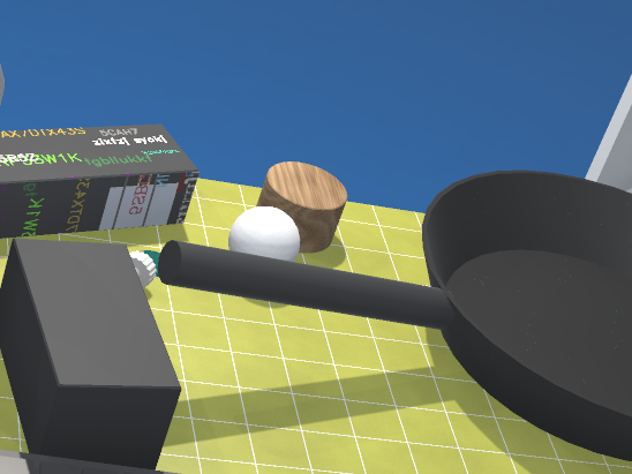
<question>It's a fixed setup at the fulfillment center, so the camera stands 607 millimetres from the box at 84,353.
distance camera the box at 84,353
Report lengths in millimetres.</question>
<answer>607 millimetres</answer>
